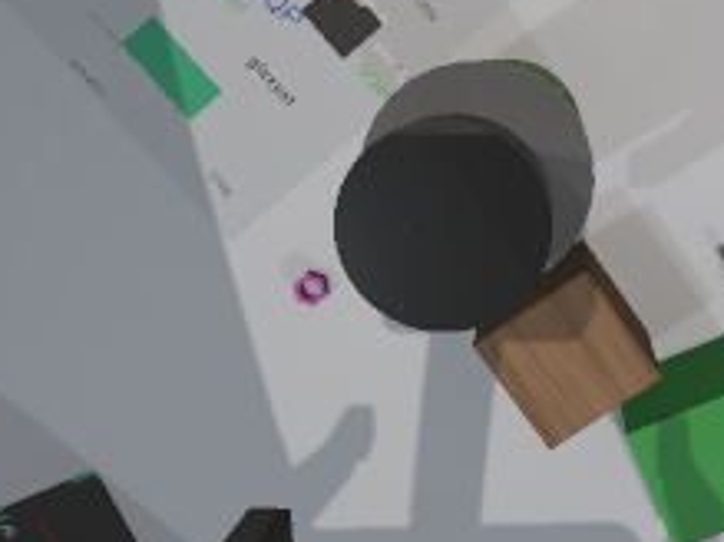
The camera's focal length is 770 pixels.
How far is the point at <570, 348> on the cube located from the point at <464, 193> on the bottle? around 123 millimeters
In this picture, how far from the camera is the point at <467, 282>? around 109 millimeters
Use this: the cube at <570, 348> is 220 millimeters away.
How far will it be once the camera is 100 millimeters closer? 120 millimeters
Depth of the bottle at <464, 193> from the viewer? around 108 millimeters
